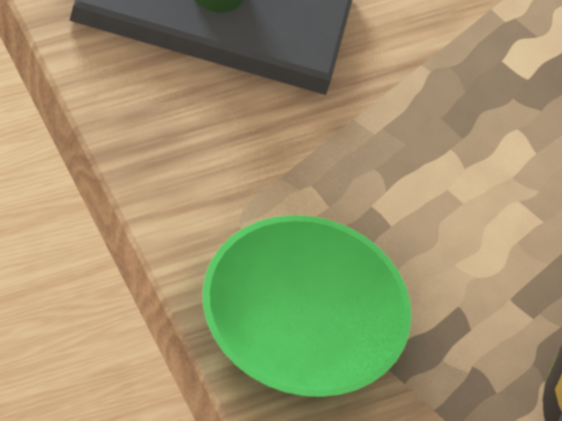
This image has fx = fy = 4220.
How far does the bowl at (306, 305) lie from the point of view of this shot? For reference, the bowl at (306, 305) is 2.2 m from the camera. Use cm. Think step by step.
Depth = 220.0 cm (as stated)
There's nothing to calculate: the depth is 220.0 cm.
